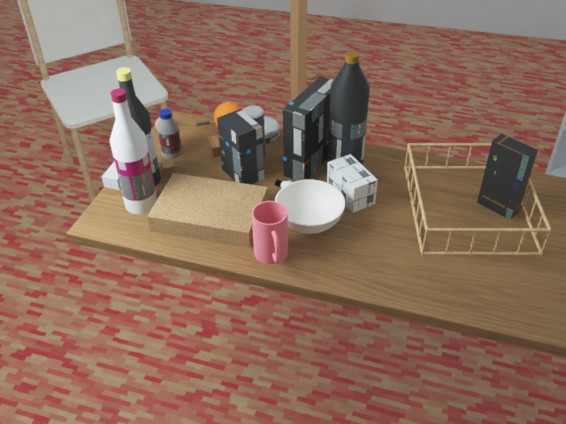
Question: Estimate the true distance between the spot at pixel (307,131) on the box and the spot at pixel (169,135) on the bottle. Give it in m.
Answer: 0.36 m

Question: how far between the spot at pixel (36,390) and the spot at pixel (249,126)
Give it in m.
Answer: 1.28 m

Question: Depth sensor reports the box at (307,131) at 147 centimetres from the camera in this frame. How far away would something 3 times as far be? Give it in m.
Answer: 4.41 m

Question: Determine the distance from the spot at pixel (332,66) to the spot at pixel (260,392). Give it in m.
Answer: 2.18 m

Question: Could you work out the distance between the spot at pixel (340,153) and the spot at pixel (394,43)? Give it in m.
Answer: 2.62 m

